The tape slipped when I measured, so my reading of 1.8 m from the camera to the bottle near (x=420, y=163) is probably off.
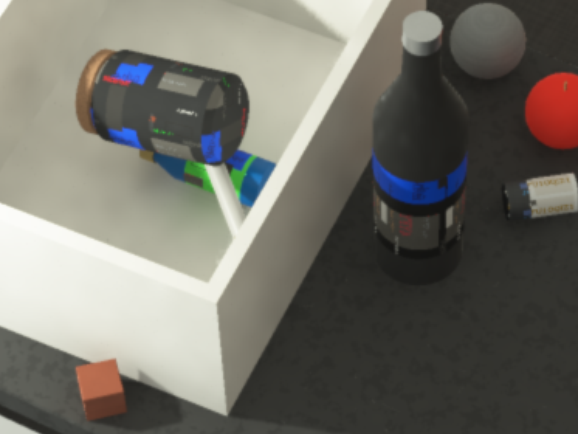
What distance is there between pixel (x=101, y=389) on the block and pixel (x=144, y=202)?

0.21 m.

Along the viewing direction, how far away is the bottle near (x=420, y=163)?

2.08 m.

